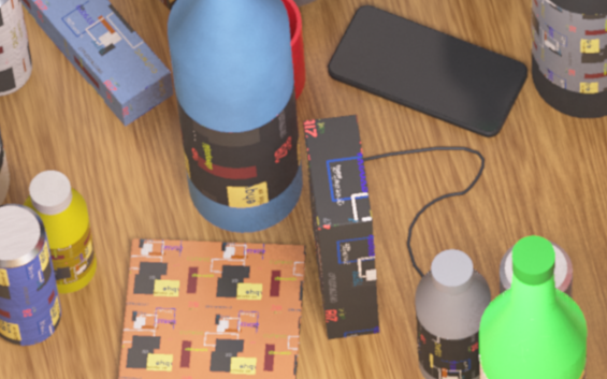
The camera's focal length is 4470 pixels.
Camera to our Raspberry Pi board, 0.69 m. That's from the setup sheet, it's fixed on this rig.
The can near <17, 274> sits 3.3 m from the camera.
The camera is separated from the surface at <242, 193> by 3.4 m.
